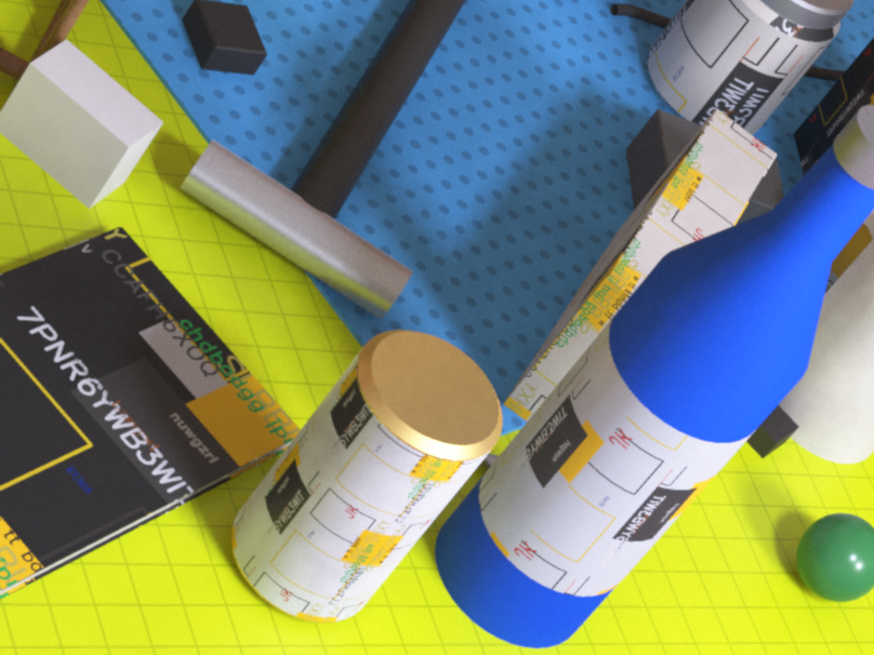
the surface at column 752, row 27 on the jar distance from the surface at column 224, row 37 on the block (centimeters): 30
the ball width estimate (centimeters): 4
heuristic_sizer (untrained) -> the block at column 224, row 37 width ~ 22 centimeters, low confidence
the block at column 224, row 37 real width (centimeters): 4
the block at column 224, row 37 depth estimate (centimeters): 147
